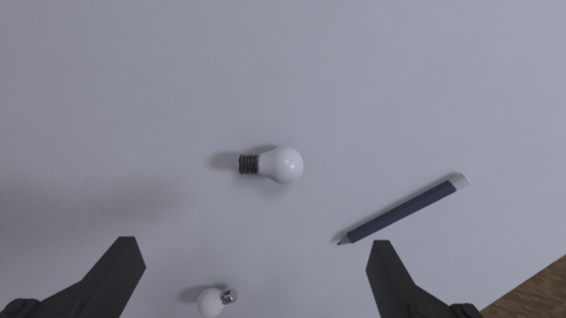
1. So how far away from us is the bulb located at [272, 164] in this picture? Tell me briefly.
18.6cm from the camera.
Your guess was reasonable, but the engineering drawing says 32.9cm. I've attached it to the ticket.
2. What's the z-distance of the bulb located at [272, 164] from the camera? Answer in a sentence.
The depth is 32.9cm.
